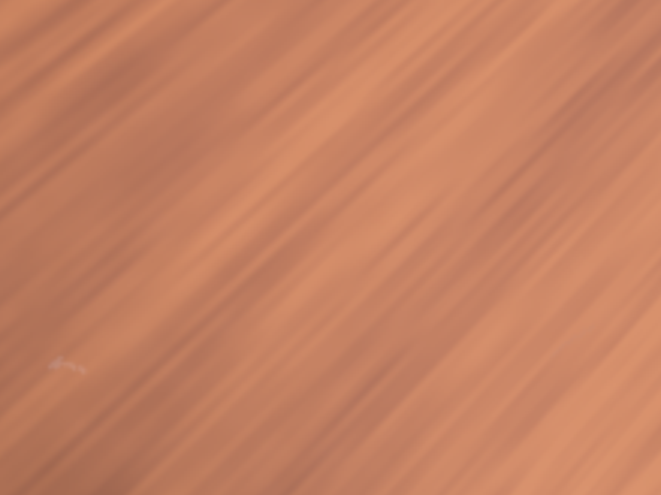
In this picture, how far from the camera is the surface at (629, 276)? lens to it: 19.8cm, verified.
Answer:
19.8cm
